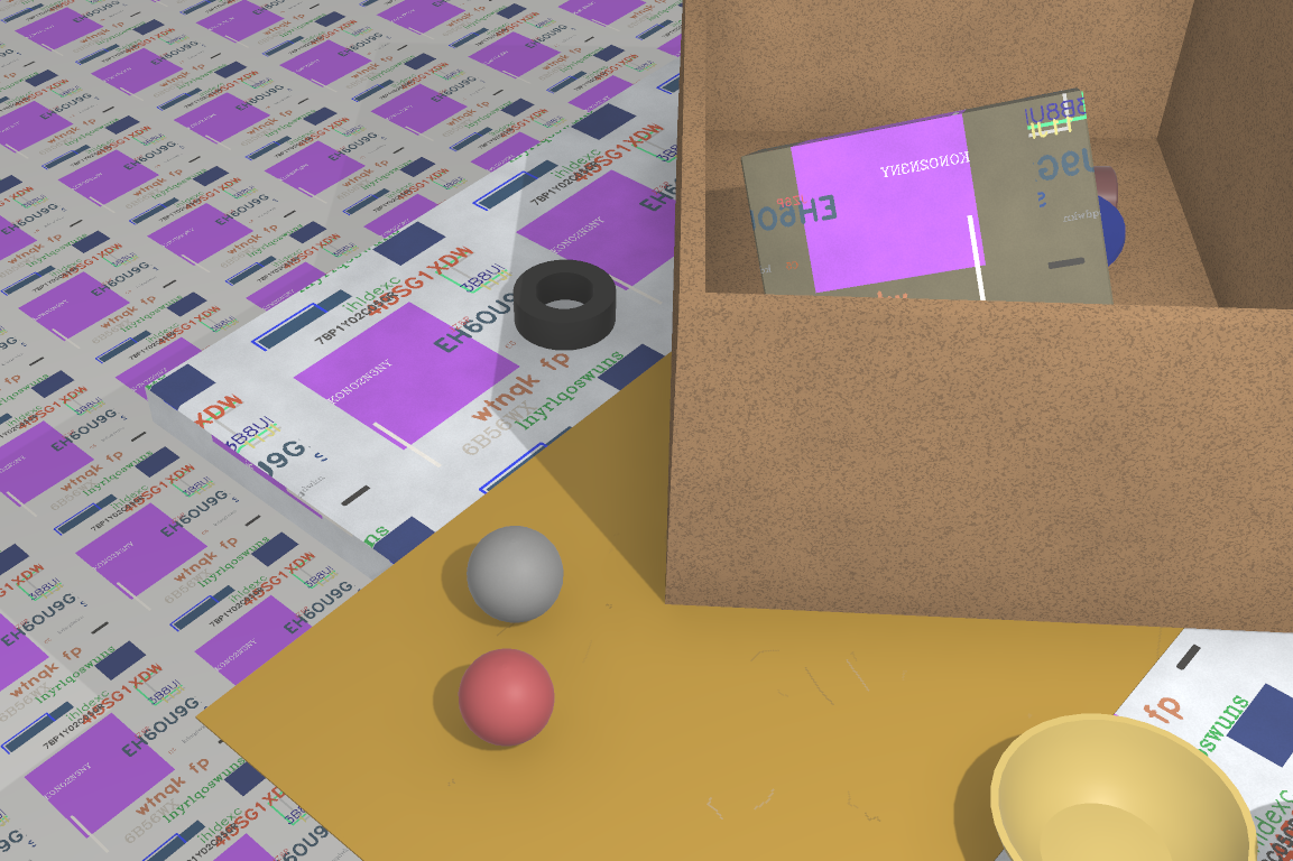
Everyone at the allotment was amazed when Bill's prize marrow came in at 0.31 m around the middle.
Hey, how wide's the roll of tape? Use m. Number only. 0.054
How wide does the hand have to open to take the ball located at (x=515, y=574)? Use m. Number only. 0.041
